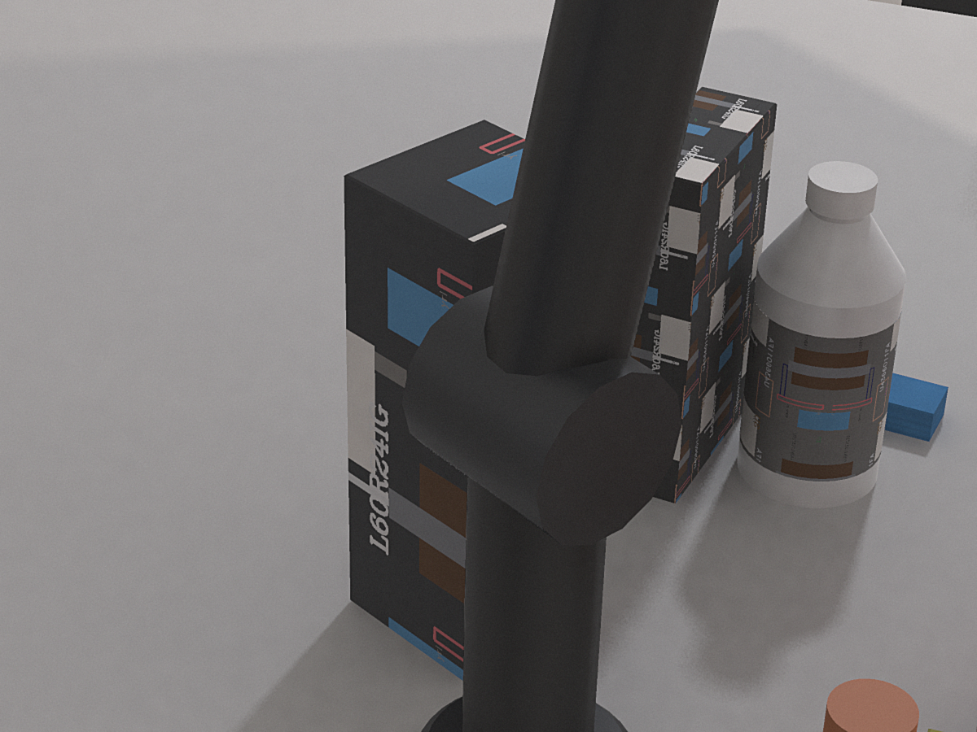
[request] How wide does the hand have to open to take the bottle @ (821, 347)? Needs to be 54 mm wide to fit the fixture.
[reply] 65 mm
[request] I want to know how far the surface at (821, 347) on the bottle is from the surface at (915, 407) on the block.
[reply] 111 mm
